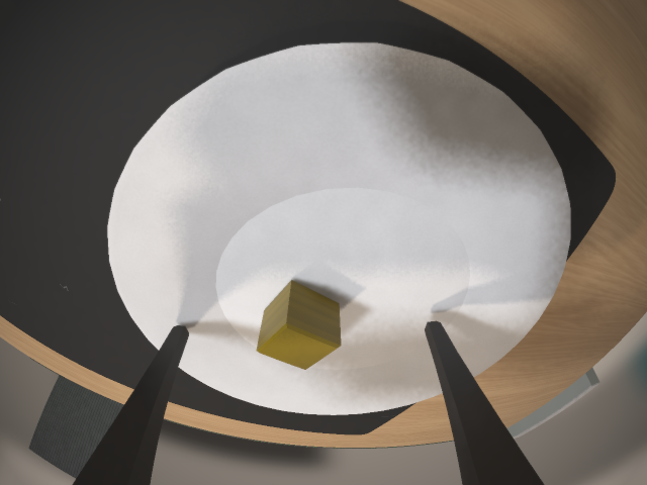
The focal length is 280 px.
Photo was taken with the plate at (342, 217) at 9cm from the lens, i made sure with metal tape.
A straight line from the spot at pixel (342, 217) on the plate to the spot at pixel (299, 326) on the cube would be 4cm long.
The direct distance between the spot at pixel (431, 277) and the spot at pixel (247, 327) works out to 8cm.
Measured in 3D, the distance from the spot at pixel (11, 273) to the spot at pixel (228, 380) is 19cm.
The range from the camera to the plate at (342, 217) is 9cm.
